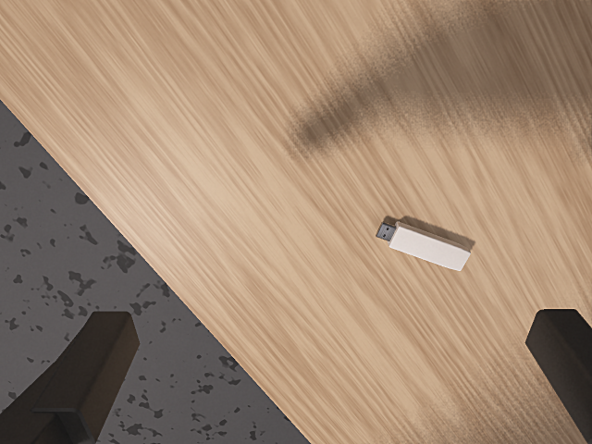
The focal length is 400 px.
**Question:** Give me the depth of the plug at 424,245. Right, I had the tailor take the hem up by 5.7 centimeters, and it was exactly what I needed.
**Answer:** 18.5 centimeters

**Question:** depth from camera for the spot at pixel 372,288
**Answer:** 20.3 centimeters

